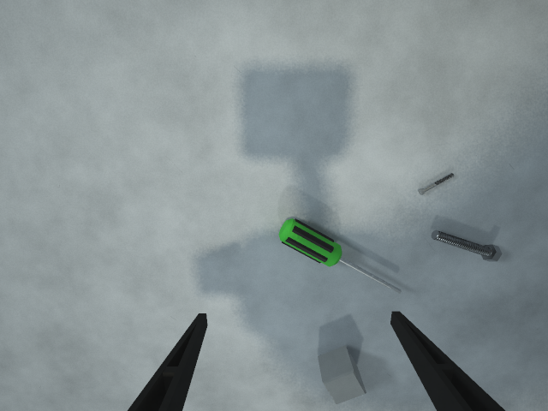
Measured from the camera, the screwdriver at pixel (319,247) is 20.1cm away.
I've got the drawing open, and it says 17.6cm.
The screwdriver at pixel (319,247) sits 17.6cm from the camera.
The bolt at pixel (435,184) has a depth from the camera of 17.8cm.
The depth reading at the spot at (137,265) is 20cm.
